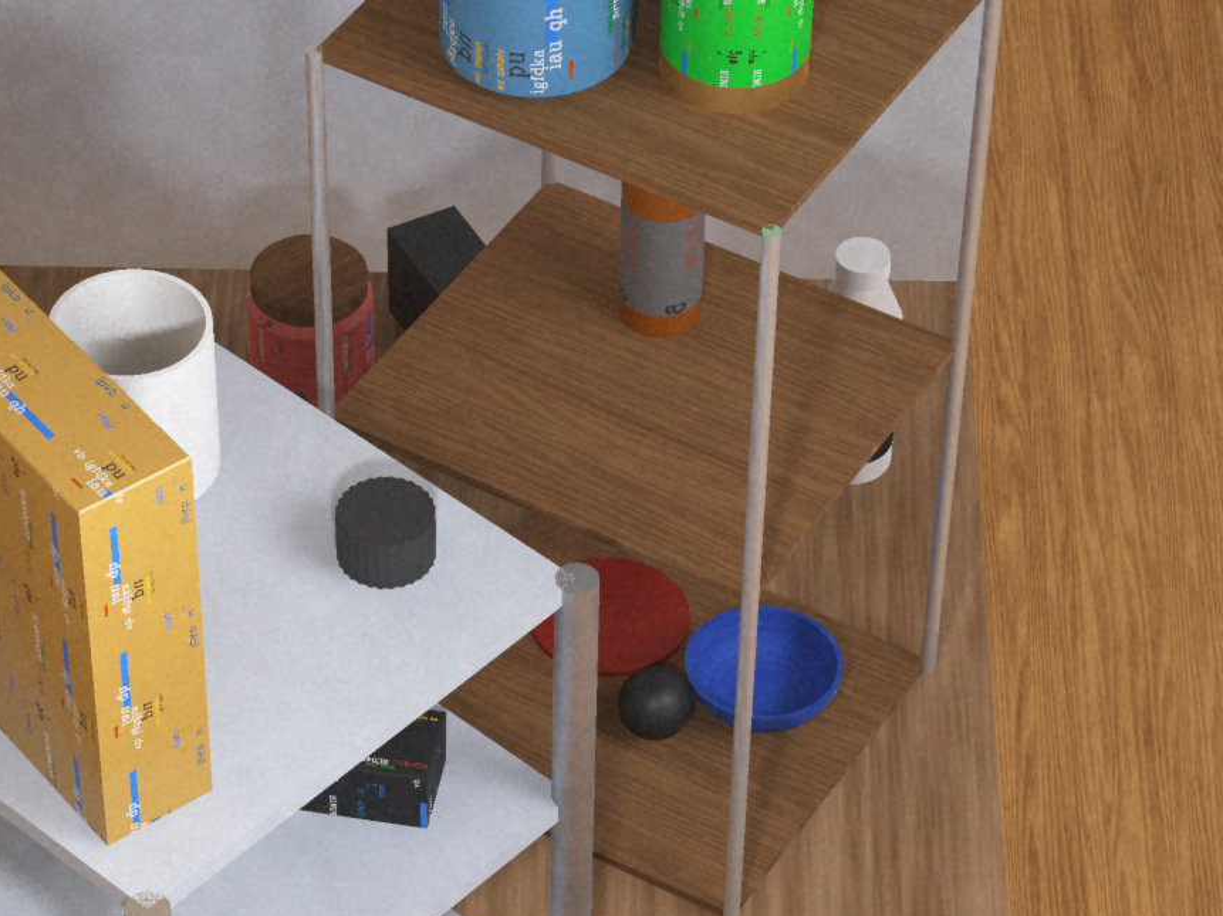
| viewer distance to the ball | 245cm |
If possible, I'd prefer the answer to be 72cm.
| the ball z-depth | 245cm |
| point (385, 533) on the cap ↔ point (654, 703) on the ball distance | 37cm |
